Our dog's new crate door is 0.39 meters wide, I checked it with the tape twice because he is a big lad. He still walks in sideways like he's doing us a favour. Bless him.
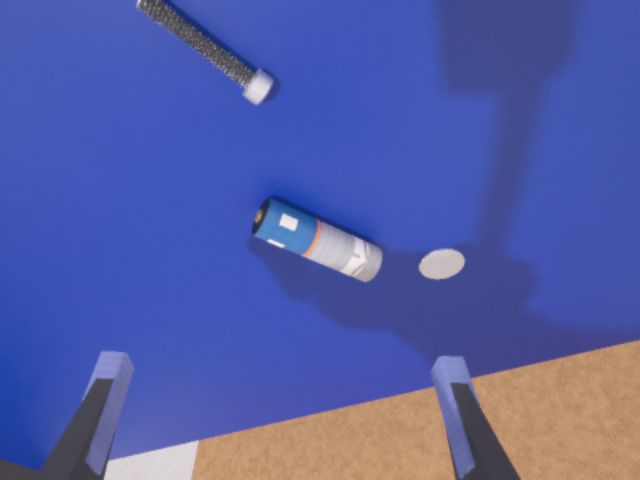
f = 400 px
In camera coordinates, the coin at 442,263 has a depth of 0.24 meters.
